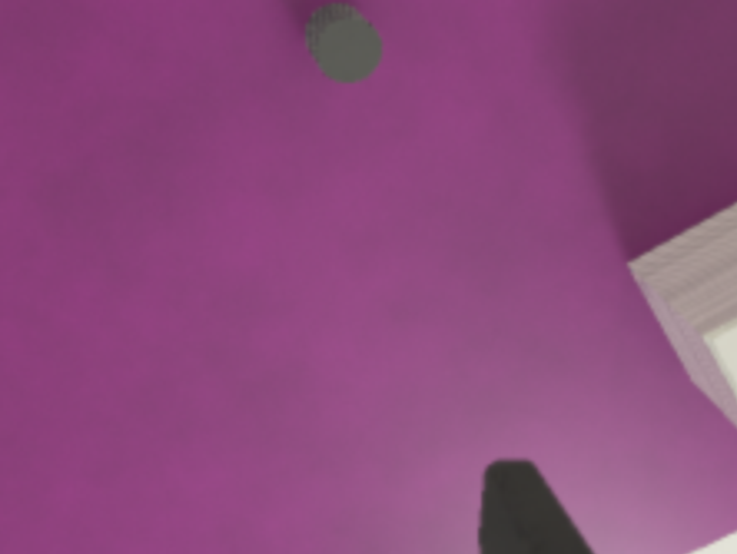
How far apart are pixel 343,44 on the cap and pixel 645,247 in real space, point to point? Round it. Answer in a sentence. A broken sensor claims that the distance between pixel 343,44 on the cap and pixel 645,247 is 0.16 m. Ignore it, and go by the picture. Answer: A string stretched from pixel 343,44 on the cap to pixel 645,247 would measure 0.13 m.
